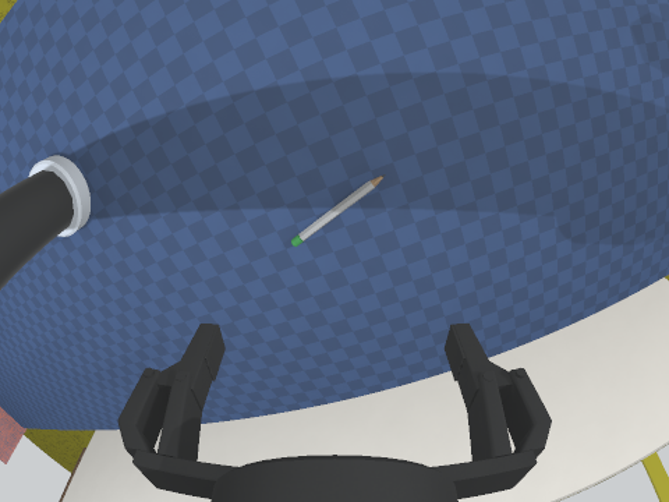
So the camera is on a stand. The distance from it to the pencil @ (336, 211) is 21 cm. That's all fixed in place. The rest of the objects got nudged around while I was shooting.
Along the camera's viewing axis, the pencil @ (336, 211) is 21 cm out.
